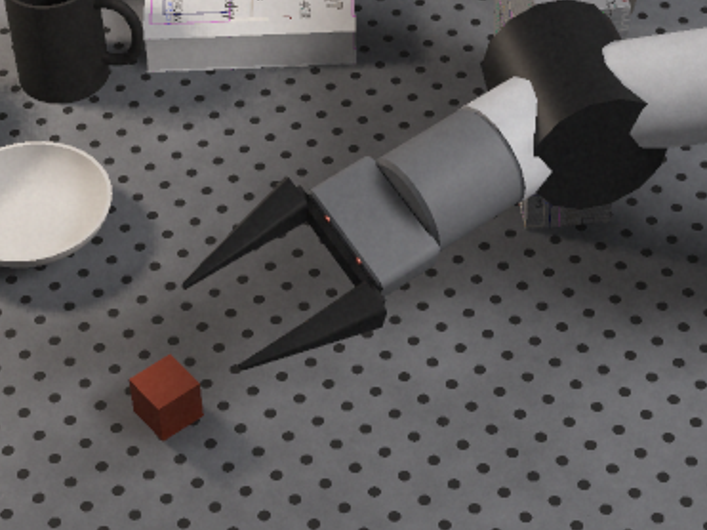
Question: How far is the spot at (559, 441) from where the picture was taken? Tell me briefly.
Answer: 1.37 metres from the camera.

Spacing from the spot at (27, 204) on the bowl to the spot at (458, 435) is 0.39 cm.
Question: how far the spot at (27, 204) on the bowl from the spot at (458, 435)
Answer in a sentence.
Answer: I think there's been a mix-up: it looks like 0.39 metres, not 0.39 cm.

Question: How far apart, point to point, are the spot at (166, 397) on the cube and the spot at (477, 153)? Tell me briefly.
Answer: About 0.27 metres.

